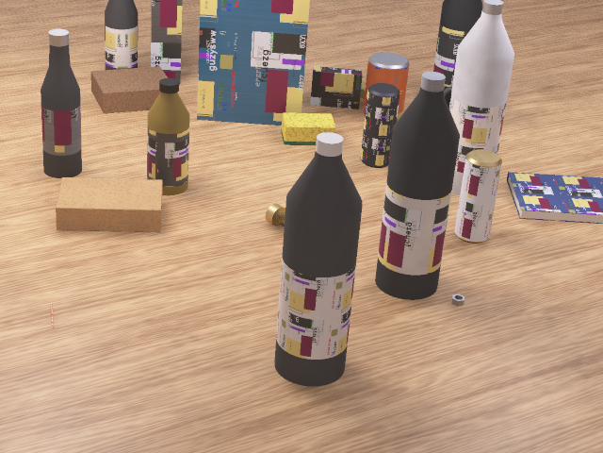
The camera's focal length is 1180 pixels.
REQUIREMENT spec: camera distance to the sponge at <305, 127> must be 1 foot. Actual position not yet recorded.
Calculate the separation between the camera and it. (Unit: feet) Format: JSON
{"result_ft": 6.6}
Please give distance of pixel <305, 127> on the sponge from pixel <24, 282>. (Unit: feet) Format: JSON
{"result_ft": 2}
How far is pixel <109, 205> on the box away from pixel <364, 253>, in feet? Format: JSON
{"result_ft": 1.2}
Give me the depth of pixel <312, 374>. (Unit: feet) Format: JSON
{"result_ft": 4.7}
